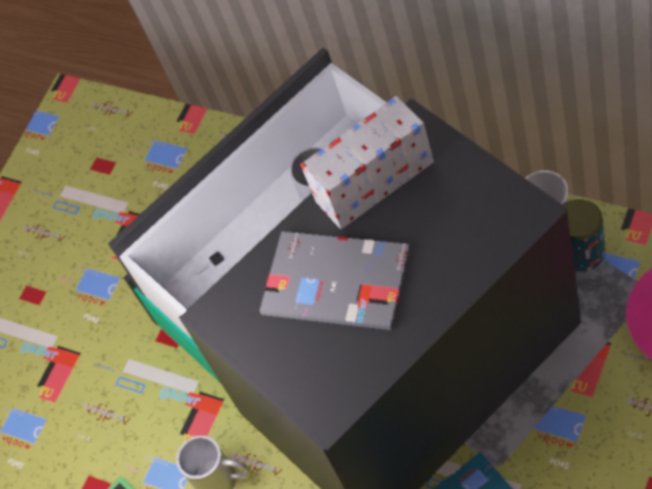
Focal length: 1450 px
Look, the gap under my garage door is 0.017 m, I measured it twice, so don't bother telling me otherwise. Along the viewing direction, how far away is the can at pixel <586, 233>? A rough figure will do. ~2.2 m
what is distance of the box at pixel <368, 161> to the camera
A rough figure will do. ~2 m
